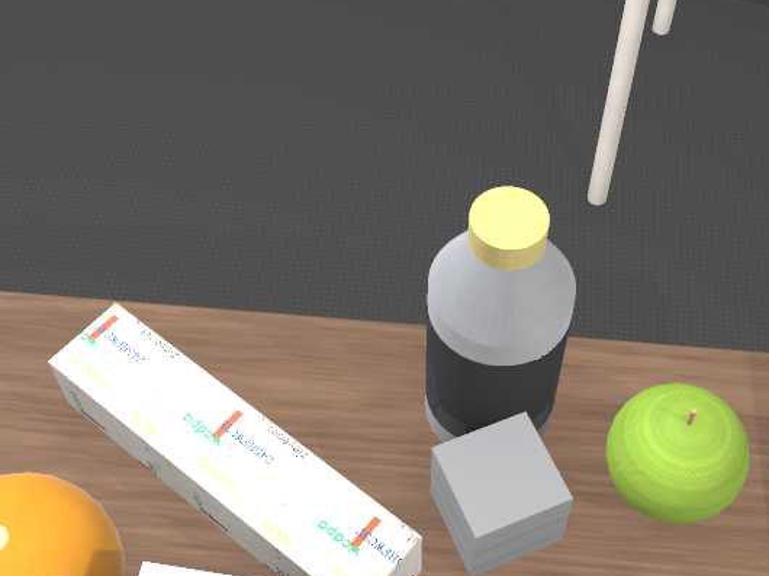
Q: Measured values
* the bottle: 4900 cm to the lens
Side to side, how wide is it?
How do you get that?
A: 4900 cm can't be right, so I'll go by the picture.
Depth ≈ 47.3 cm
Opposite edges: (427, 313), (570, 316)
Span in the image = √((570 - 427)² + (316 - 313)²) = 143 px
Focal length ≈ 1190 px
True span = depth × span in the image / focal length = 47.3 × 143 / 1190 = 5.7 cm
